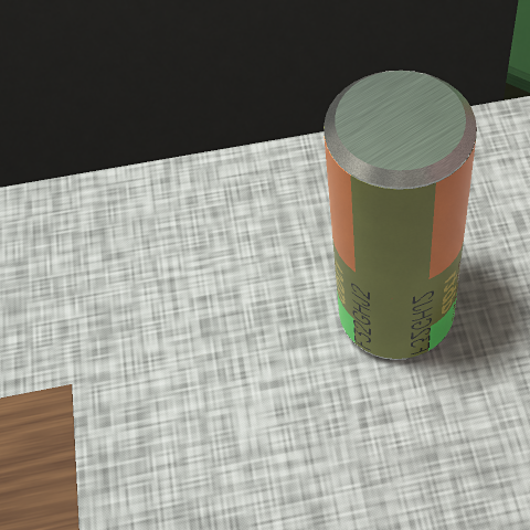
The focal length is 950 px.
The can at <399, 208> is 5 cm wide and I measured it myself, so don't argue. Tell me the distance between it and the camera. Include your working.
True size ≈ 5.0 cm (given)
Edge pixels: (330, 215), (466, 215)
Size in the image = 466 - 330 = 136 px
Distance = focal length * true size / size in the image = 950 * 5.0 / 136 = 34.9 cm
